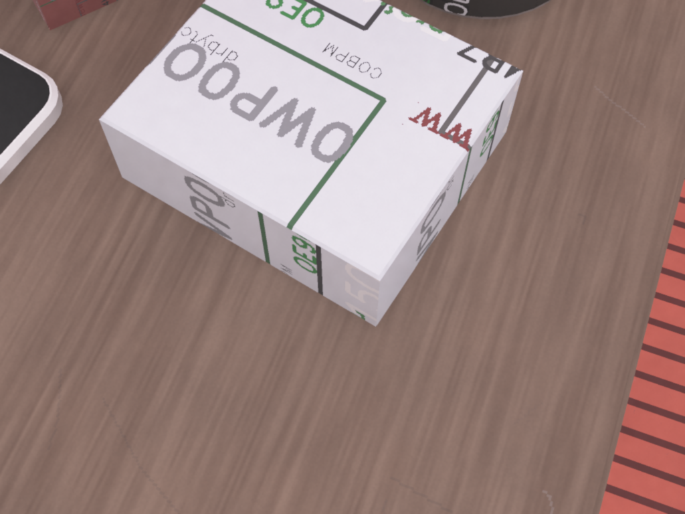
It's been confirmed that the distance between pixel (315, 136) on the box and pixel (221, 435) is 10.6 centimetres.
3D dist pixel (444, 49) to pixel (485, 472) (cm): 14.8
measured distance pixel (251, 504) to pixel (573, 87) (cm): 20.6
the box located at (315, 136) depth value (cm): 32.4
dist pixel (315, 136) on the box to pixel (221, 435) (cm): 10.6
